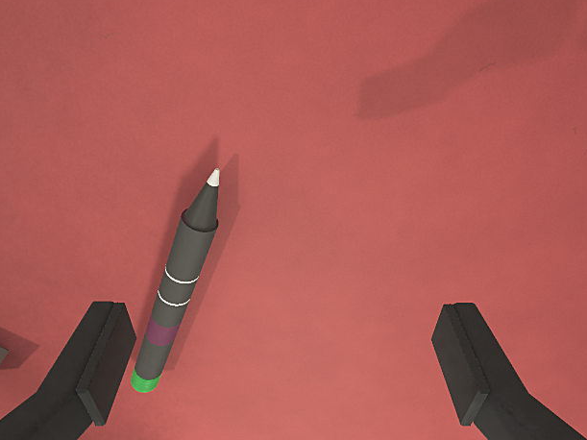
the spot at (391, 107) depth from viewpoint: 13.9 centimeters.
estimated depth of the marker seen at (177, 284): 17 centimeters.
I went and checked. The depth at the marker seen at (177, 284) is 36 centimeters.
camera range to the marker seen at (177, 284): 36 centimeters.
